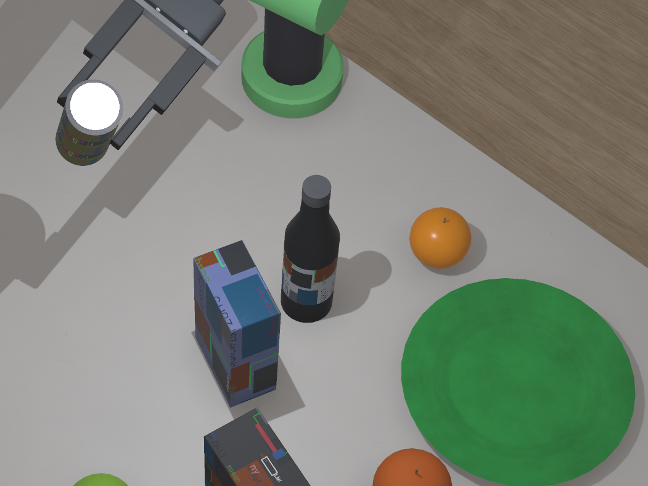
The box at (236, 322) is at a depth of 1.59 meters.
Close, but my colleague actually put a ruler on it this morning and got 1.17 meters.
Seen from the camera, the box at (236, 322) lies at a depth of 1.17 meters.
